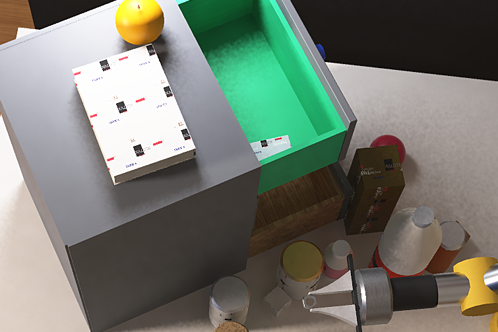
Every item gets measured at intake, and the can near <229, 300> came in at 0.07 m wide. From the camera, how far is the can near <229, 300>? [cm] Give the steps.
Actual size = 7.0 cm (as stated)
Opposite edges: (210, 300), (249, 302)
Apparent size = √((249 − 210)² + (302 − 300)²) = 39 px
Focal length ≈ 1110 px
Depth = focal length × actual size / apparent size = 1110 × 7.0 / 39 = 199.2 cm
